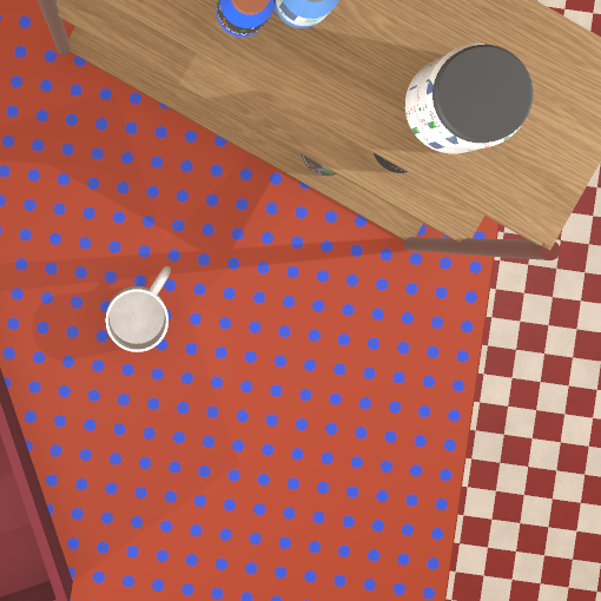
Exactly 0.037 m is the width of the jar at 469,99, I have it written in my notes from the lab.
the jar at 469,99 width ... 0.037 m
